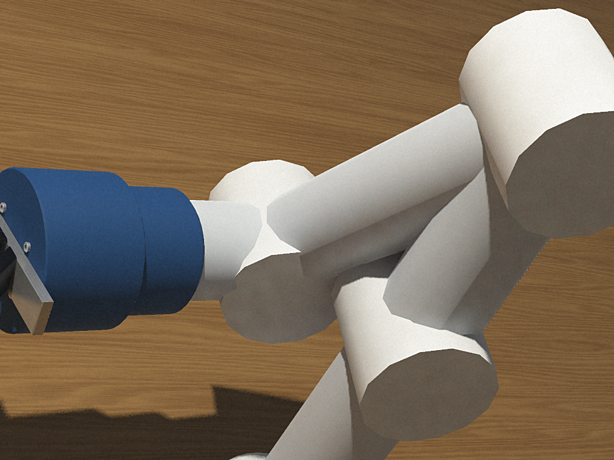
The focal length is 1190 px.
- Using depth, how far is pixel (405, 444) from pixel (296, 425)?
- about 22 centimeters
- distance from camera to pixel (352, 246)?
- about 61.6 centimeters
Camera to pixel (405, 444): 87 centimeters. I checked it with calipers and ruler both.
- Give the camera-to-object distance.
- 87 centimeters
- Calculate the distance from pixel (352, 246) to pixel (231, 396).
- about 24.8 centimeters
